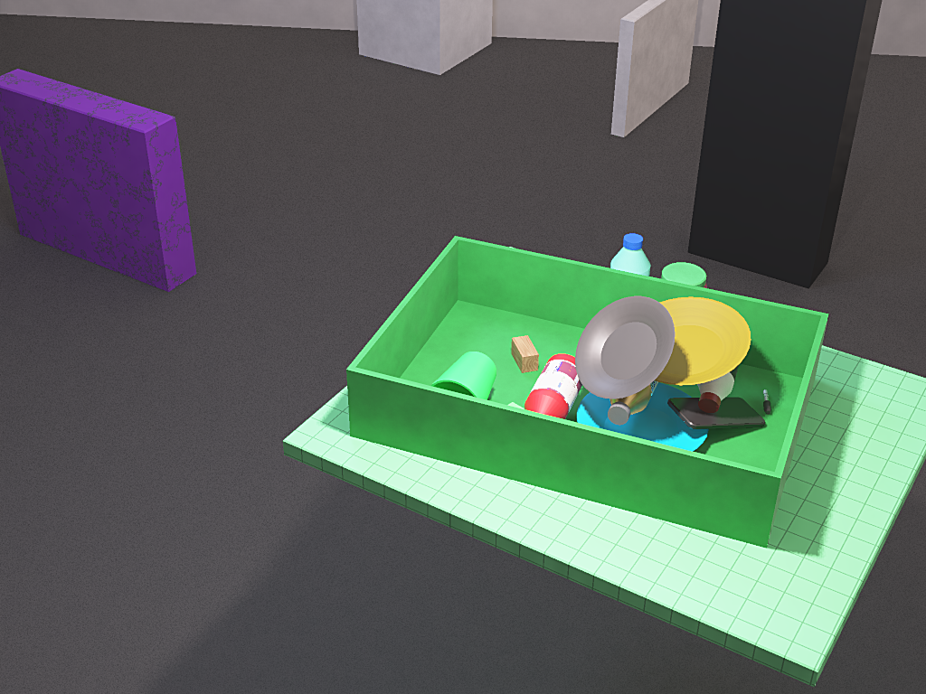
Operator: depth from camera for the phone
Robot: 1.78 meters
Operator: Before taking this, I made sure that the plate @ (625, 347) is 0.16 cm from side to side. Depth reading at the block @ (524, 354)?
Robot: 1.9 meters
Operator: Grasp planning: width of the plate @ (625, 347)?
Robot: It looks closer to 0.16 meters, so I'd double-check that 0.16 cm.
